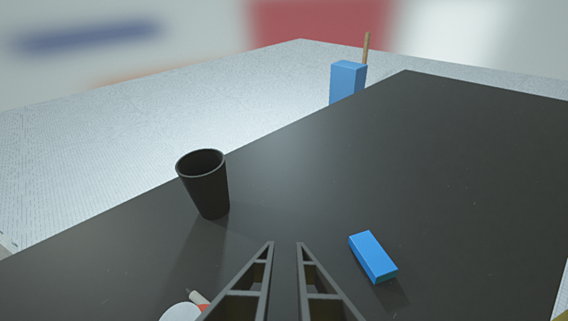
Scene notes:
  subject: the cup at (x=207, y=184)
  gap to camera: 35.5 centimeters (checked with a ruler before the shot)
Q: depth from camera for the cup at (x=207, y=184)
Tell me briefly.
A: 35.5 centimeters.
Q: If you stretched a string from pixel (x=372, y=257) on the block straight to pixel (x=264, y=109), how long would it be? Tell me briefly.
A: 261.5 centimeters
